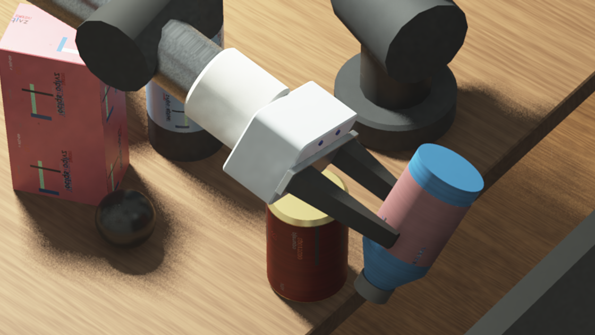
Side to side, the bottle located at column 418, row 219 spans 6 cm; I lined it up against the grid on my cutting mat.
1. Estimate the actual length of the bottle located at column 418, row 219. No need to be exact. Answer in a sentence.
The overall length of the bottle located at column 418, row 219 works out to 14 cm.
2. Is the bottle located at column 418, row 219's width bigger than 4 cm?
yes
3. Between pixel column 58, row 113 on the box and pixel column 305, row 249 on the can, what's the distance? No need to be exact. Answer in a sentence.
Taking depth into account, pixel column 58, row 113 on the box and pixel column 305, row 249 on the can are 28 cm apart.
